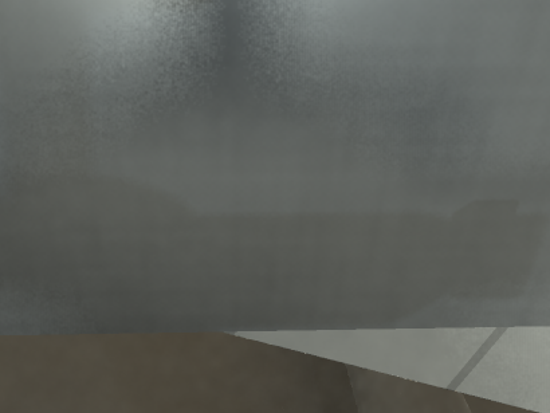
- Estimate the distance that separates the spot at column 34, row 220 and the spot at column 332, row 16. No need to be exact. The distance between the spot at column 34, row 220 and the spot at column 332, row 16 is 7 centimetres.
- 7 centimetres
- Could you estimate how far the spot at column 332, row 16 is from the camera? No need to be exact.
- 10 centimetres
